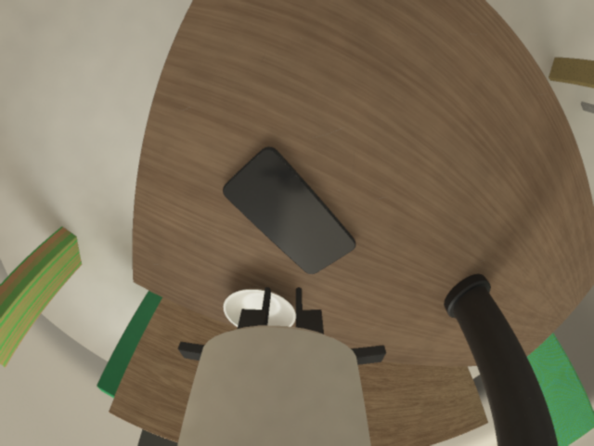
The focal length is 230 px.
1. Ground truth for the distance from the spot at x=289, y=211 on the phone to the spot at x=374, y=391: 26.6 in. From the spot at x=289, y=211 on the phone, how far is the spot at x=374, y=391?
Straight line: 26.6 in.
